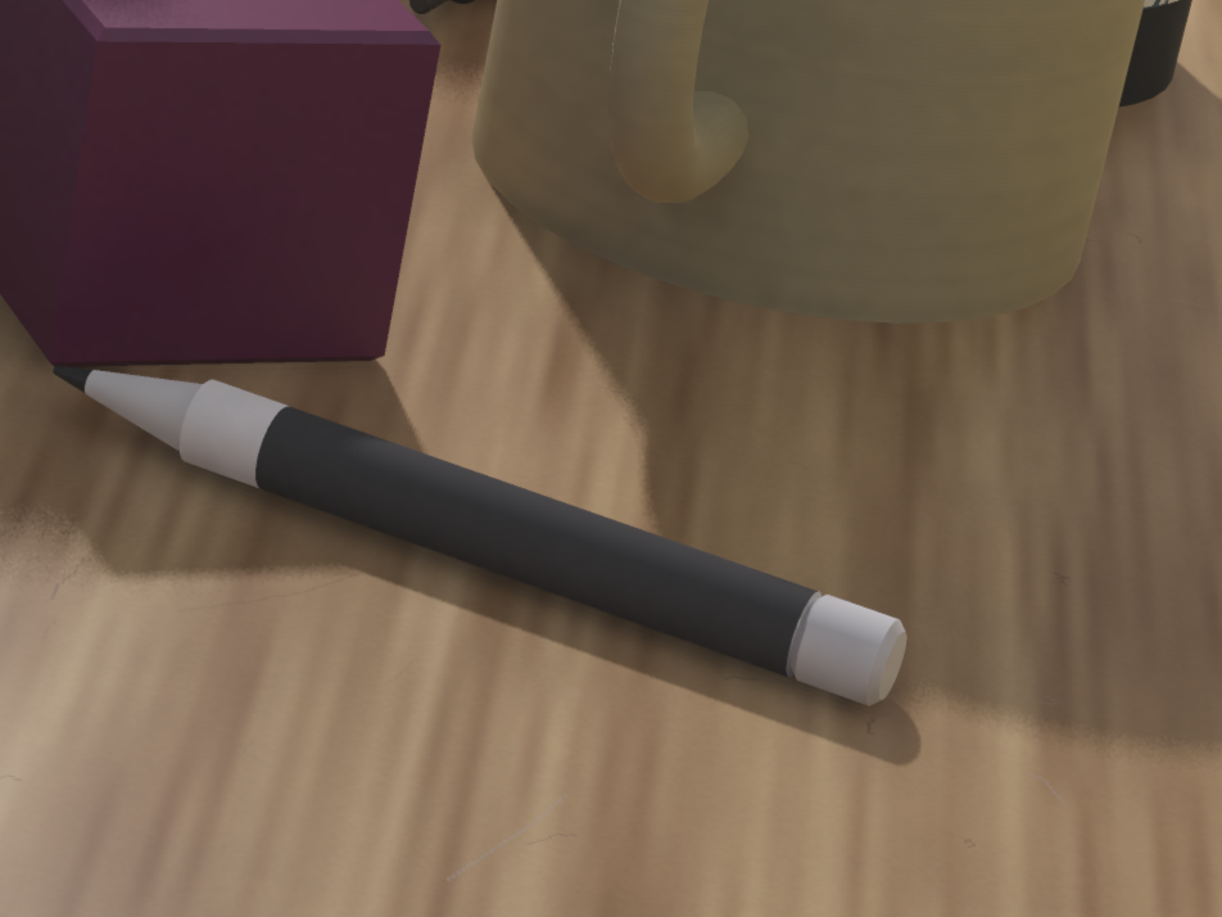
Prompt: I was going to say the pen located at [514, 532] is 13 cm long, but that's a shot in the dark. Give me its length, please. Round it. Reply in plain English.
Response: About 10 cm, I think.

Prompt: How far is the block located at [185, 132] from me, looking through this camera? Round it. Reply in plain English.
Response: Close to 52 cm.

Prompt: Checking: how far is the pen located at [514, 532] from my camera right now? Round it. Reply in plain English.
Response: I'd estimate 49 cm.

